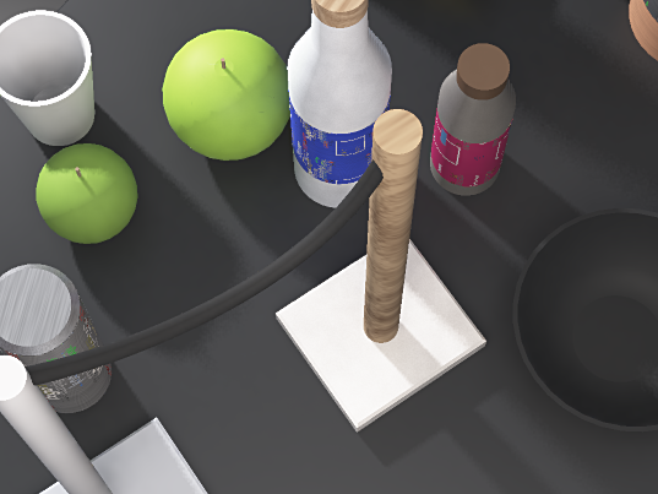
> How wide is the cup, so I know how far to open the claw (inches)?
about 2.5 inches
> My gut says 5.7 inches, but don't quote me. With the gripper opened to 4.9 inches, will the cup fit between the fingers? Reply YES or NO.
YES
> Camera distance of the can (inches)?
about 32.8 inches
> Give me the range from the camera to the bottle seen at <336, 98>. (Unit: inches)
about 33.9 inches
